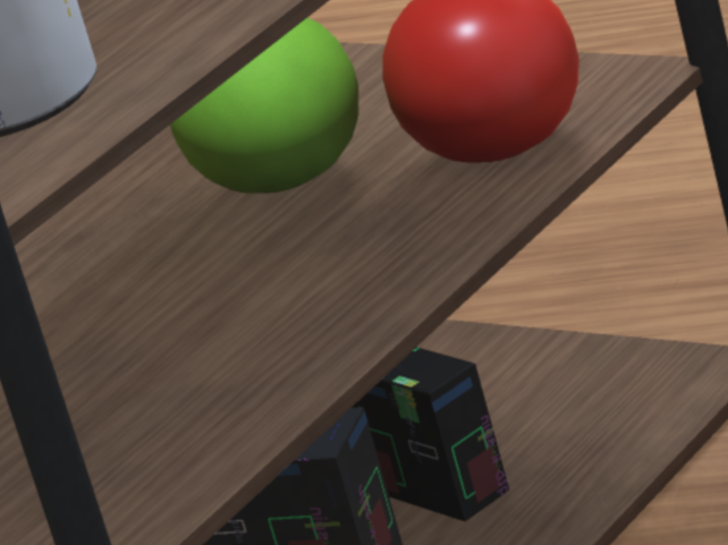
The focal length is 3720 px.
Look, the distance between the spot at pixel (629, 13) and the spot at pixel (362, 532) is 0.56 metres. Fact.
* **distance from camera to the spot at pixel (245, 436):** 1.24 metres
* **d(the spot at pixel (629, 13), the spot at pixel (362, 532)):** 0.56 metres
